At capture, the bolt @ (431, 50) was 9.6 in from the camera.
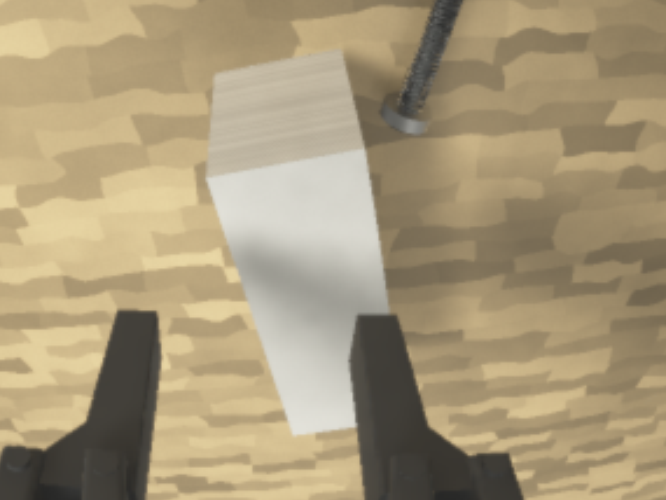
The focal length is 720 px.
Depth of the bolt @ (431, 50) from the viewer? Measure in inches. The depth of the bolt @ (431, 50) is 9.6 in.
